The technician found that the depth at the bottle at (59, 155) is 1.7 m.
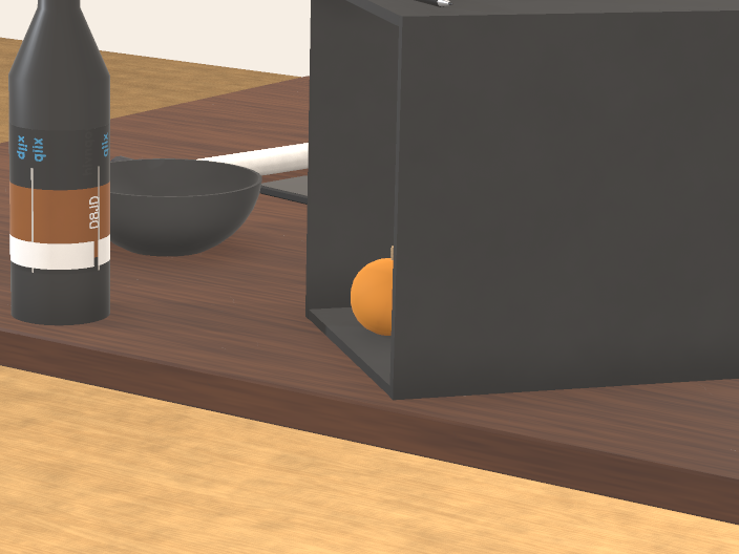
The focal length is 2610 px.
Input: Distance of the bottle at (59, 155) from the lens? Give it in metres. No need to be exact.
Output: 1.7
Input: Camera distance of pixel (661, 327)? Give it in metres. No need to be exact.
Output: 1.6
